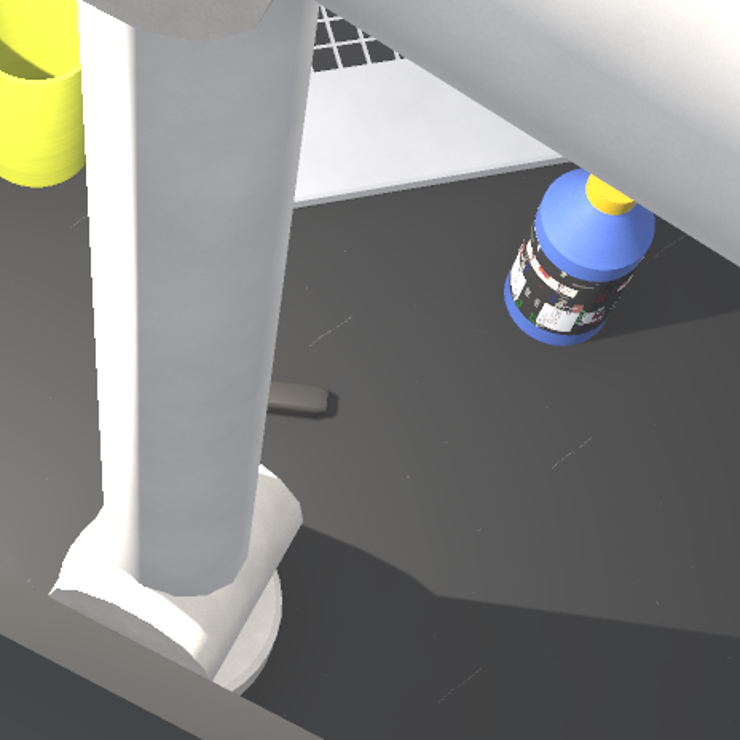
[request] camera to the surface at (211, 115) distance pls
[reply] Roughly 0.593 meters.
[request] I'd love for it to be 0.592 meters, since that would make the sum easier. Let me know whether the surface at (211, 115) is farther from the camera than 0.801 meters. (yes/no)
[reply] No.
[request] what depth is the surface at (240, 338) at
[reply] The surface at (240, 338) sits about 0.737 meters away.
